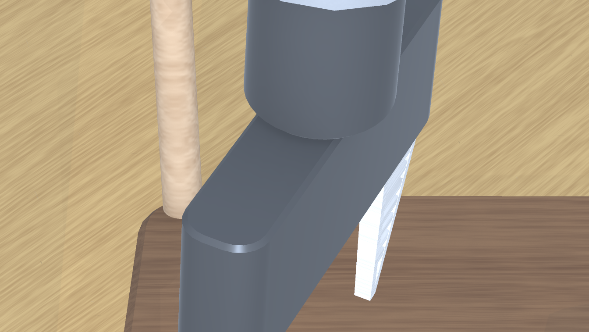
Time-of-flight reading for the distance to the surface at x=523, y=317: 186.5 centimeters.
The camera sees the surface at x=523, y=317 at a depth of 186.5 centimeters.
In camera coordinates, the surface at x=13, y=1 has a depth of 309.5 centimeters.
